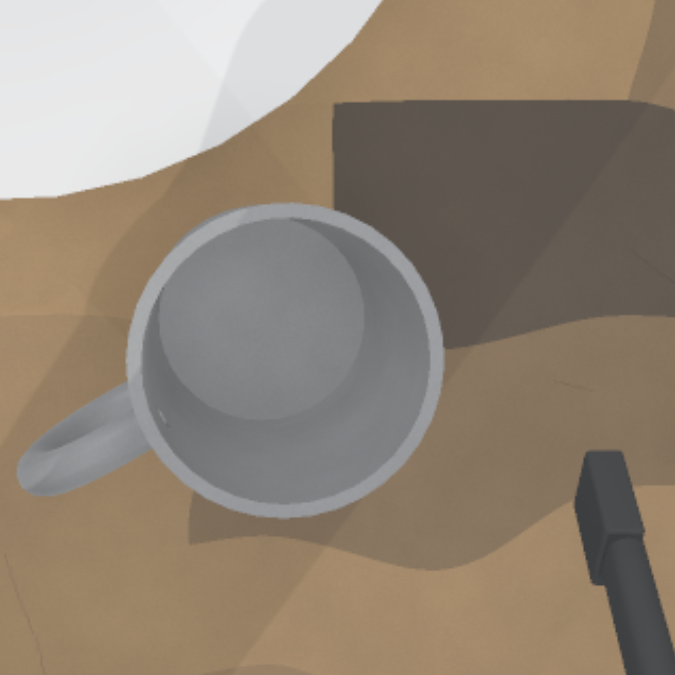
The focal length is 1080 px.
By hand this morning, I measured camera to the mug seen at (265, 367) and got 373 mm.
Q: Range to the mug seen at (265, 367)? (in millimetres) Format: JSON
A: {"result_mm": 373}
